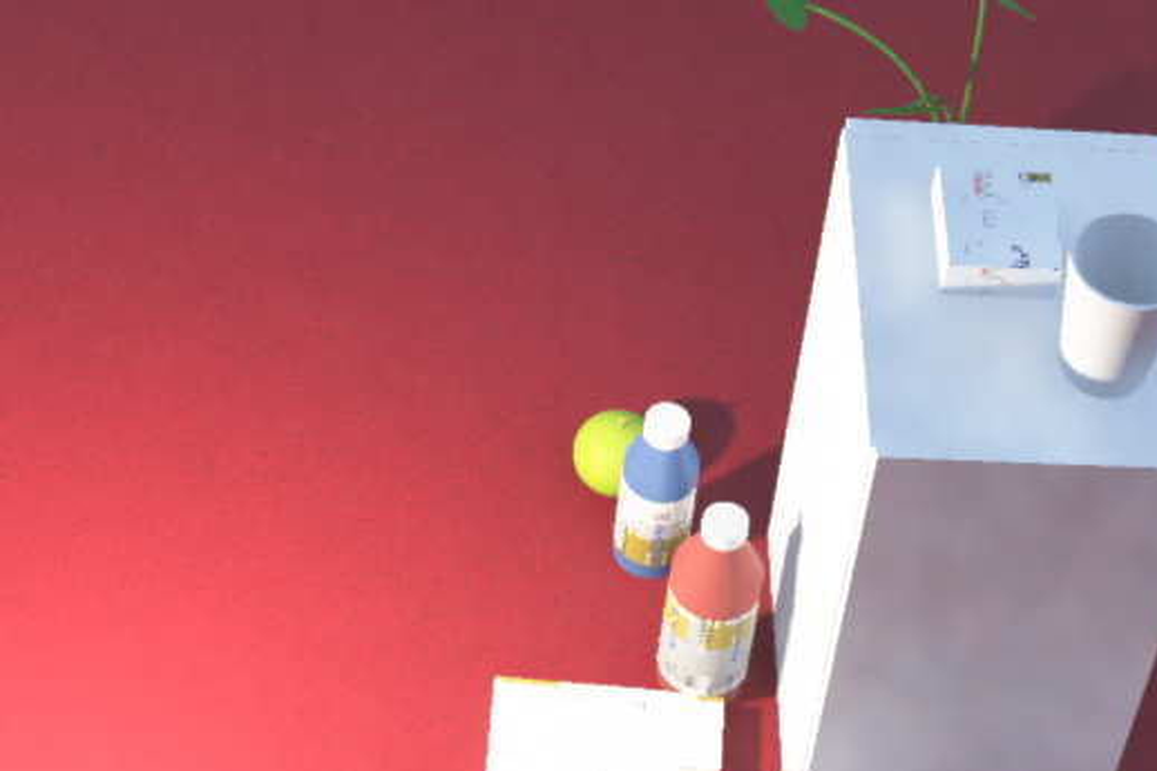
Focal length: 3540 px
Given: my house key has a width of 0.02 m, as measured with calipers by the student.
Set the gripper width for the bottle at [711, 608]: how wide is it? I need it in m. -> The bottle at [711, 608]: about 0.06 m.
